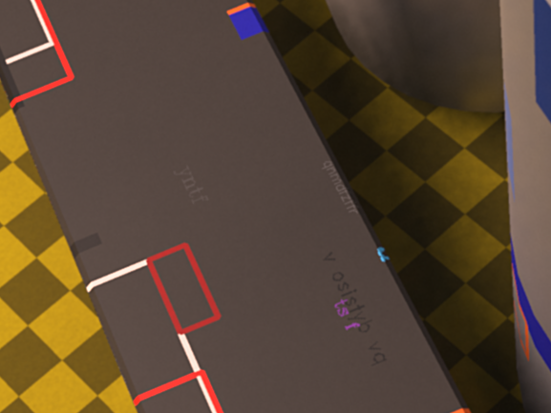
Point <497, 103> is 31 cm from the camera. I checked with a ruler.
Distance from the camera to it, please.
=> 31 cm.
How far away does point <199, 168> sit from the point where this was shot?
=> 25.6 cm.
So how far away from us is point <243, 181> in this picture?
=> 25.4 cm.
